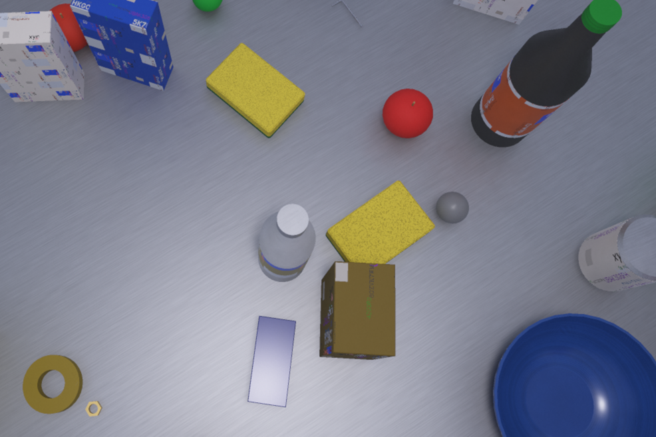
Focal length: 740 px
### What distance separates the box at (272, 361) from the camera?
854 mm

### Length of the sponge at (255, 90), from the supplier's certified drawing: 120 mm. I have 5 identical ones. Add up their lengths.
600 mm

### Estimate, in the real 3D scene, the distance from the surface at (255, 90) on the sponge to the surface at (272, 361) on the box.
352 mm

